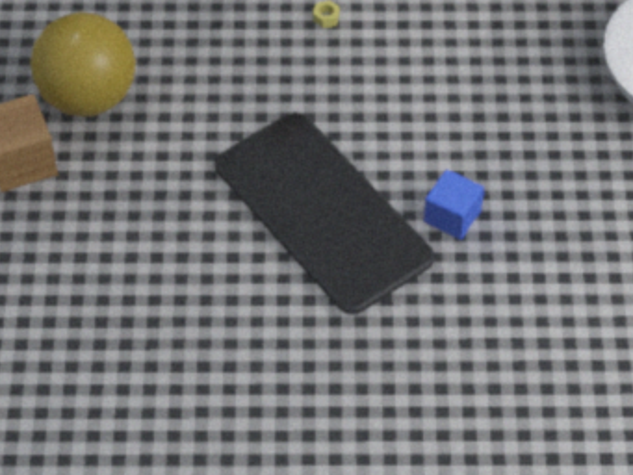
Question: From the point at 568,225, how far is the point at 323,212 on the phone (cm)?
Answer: 15.4 cm

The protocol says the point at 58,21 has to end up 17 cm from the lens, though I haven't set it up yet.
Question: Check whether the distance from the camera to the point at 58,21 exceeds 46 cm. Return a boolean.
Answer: true

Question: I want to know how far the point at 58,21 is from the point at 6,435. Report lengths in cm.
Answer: 27.2 cm

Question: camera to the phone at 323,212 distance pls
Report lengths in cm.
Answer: 125.7 cm

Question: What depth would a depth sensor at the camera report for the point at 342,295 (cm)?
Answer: 122.2 cm

